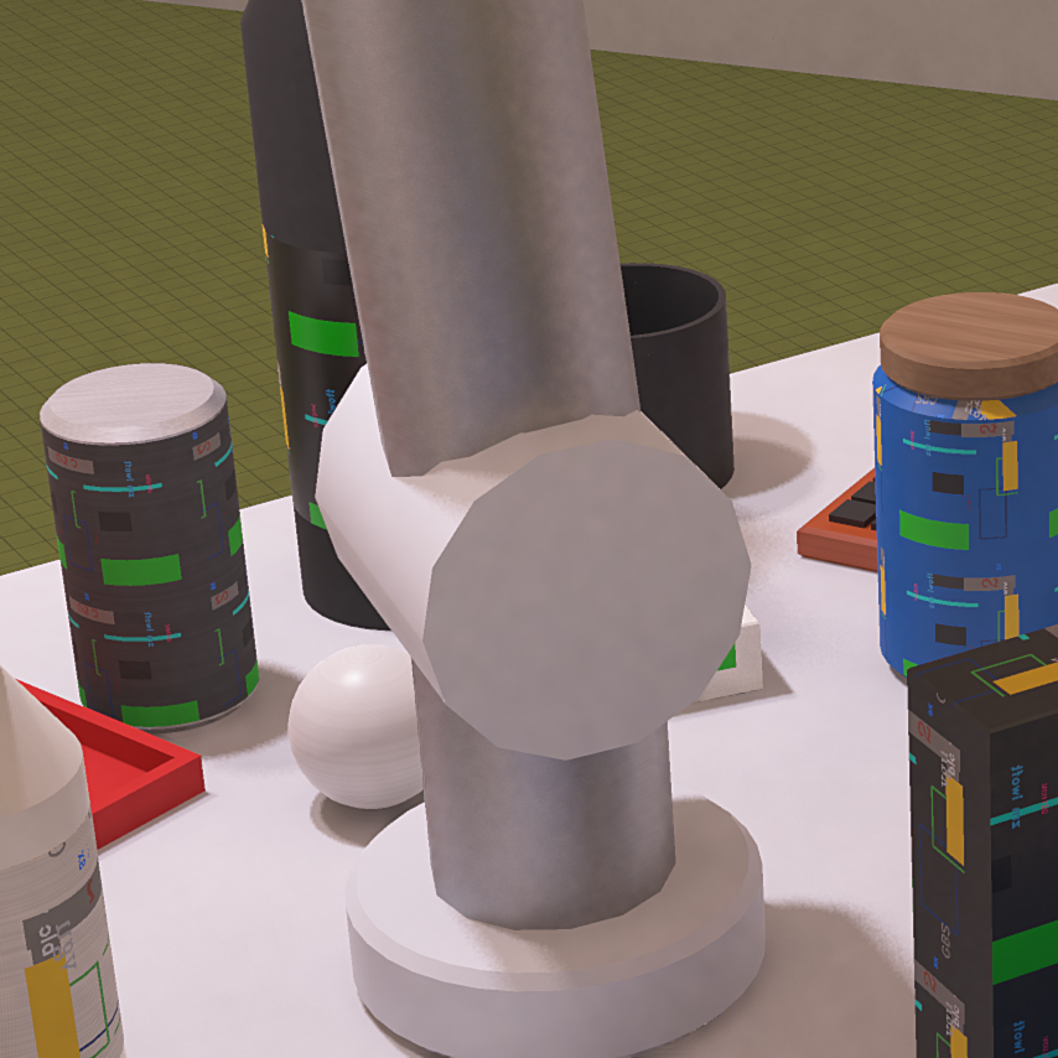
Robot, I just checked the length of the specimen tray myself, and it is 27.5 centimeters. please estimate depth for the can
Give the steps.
Physical size ≈ 13.3 cm
Edge pixels: (127, 366), (173, 731)
Apparent size = √((173 - 127)² + (731 - 366)²) = 368 px
Focal length ≈ 3390 px
Depth = focal length · physical size / apparent size = 3390 · 13.3 / 368 = 122.5 cm
